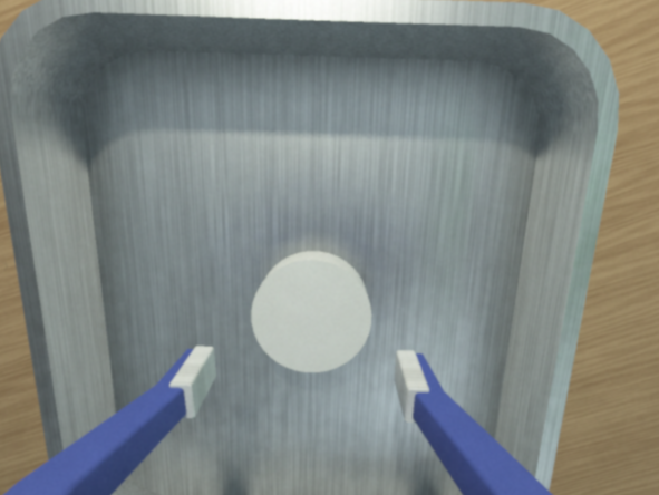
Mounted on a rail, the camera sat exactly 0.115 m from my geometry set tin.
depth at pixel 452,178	0.166 m
